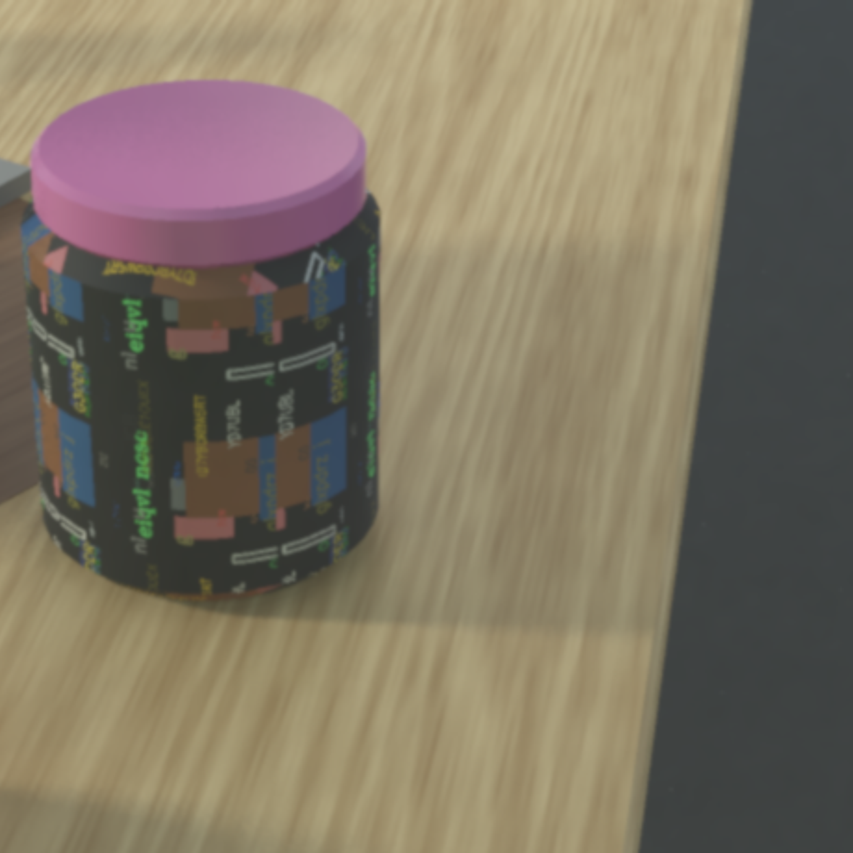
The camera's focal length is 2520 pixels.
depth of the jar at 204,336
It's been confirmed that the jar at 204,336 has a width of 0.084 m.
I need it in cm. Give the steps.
Physical size = 8.4 cm (your figure)
Endpoints: (30, 340), (379, 340)
Size in the image = 379 - 30 = 349 px
Depth = focal length * physical size / size in the image = 2520 * 8.4 / 349 = 60.7 cm
